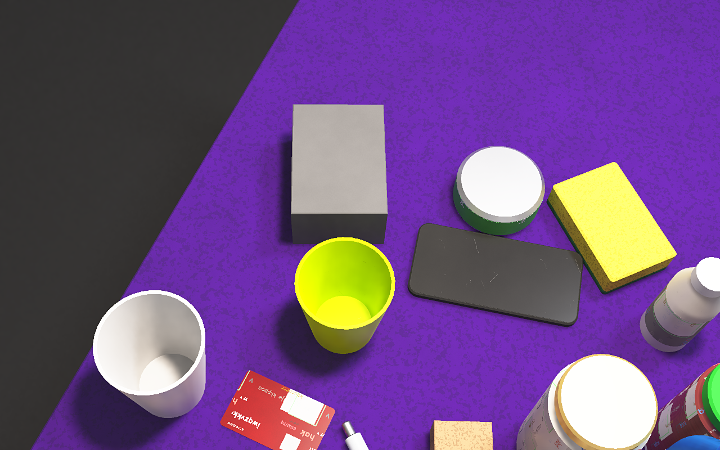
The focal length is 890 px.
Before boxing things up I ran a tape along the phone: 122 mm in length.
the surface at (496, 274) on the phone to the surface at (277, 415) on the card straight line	185 mm.
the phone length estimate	122 mm.
